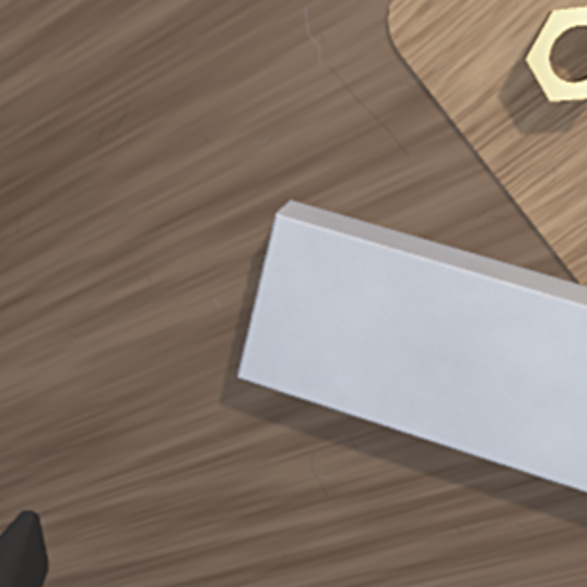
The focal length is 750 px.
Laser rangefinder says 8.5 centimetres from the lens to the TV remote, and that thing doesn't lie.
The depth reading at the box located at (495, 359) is 25.7 centimetres.
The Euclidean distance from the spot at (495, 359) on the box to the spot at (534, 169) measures 6.5 centimetres.
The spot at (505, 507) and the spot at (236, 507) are 11.6 centimetres apart.
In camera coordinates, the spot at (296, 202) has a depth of 27.9 centimetres.
